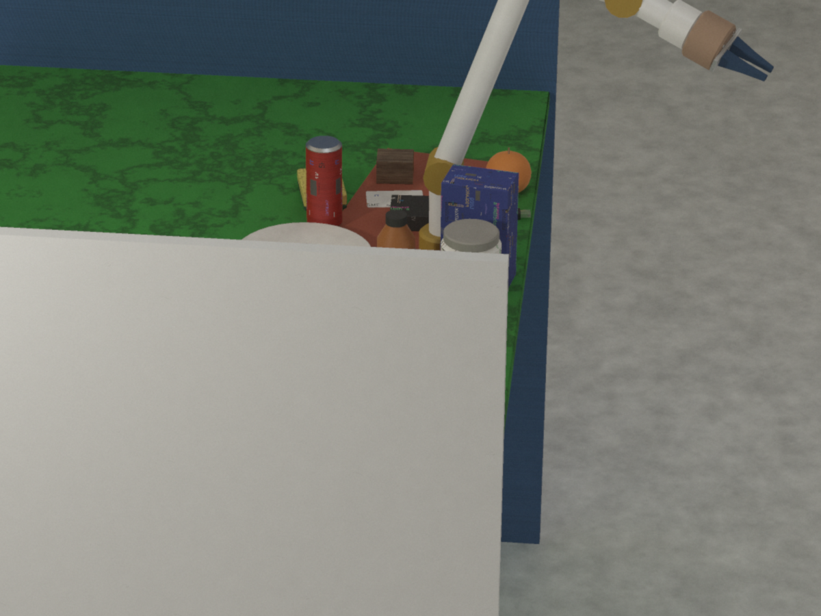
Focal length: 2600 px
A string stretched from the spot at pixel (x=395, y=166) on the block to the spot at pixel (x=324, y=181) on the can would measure 0.7 ft.
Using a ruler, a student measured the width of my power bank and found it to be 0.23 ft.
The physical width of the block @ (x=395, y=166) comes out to 0.2 ft.
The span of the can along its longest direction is 0.4 ft.
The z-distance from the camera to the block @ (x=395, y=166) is 13 ft.
